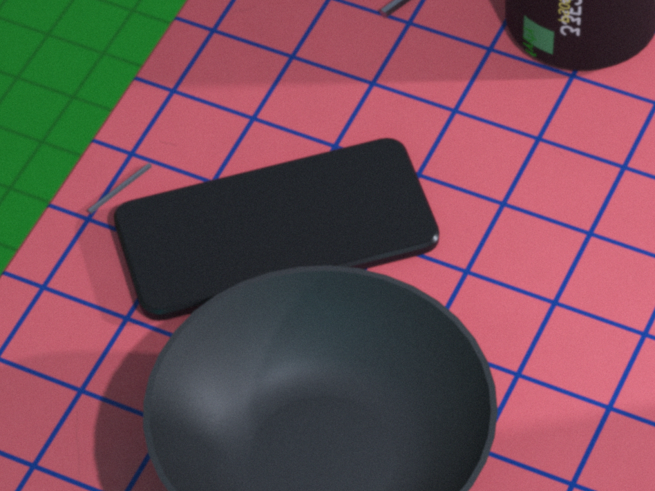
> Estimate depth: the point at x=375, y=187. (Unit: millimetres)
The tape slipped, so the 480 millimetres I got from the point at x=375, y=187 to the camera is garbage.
The point at x=375, y=187 has a depth from the camera of 1254 millimetres.
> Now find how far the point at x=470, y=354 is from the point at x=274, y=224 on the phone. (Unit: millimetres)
Measured in 3D, the distance from the point at x=274, y=224 on the phone to the point at x=470, y=354 is 141 millimetres.
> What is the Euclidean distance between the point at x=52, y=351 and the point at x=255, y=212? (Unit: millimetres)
From the point at x=52, y=351 to the point at x=255, y=212 it is 122 millimetres.
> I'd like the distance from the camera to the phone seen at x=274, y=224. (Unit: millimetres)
The phone seen at x=274, y=224 has a depth from the camera of 1241 millimetres.
